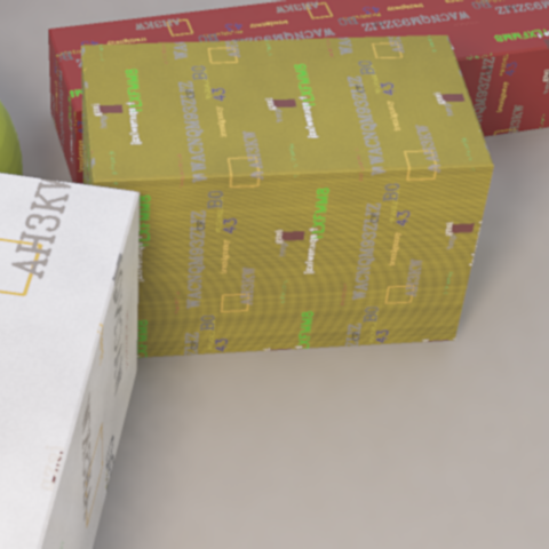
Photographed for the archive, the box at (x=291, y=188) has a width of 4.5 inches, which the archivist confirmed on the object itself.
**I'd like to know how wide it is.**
4.5 inches

